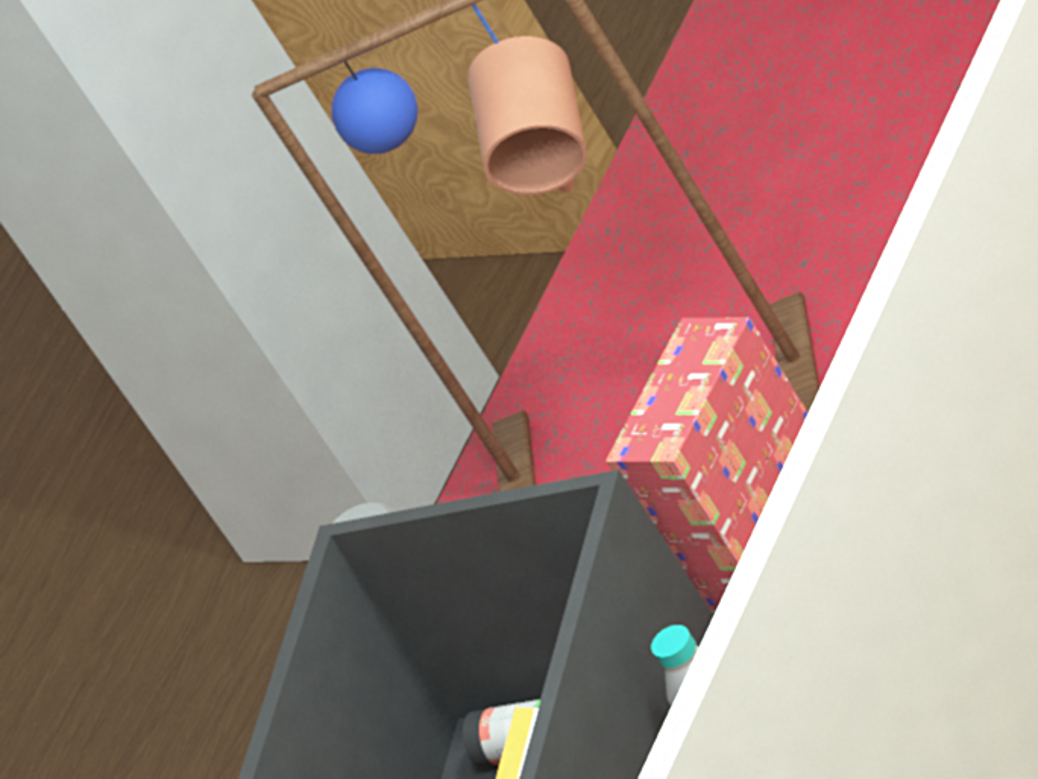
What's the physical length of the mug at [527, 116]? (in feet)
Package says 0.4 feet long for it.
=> Using the given value, 0.4 feet.
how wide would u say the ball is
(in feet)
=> 0.2 feet
